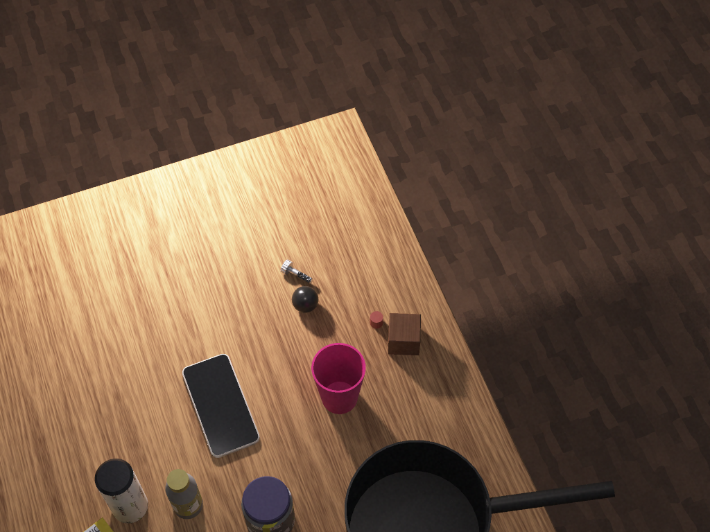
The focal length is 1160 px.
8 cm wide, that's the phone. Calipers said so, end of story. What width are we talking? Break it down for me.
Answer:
Actual size ≈ 8.0 cm (your figure)
There's nothing to calculate: the width is 8.0 cm.
